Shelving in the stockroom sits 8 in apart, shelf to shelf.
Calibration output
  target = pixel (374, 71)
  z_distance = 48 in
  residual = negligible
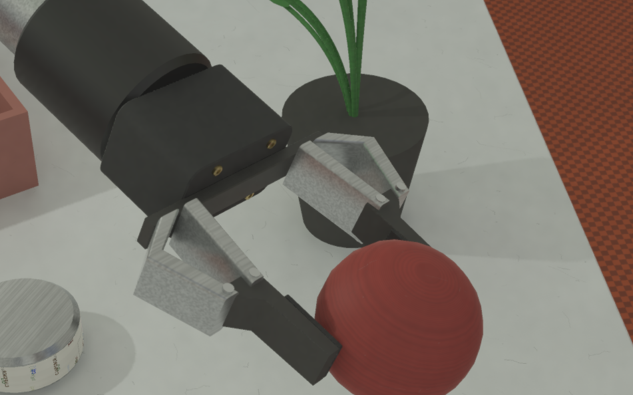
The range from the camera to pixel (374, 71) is 48 in.
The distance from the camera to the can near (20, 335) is 36 in.
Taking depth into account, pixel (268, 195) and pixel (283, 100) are 5 in apart.
